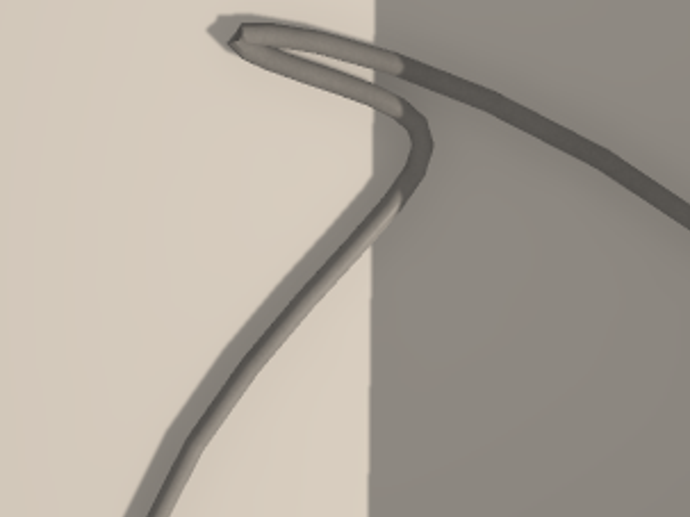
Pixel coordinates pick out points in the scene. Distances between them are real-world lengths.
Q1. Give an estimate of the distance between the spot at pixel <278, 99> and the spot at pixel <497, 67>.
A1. ~47mm.

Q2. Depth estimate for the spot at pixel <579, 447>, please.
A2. ~291mm.

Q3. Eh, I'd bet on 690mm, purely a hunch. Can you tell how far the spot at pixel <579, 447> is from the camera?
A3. ~291mm.

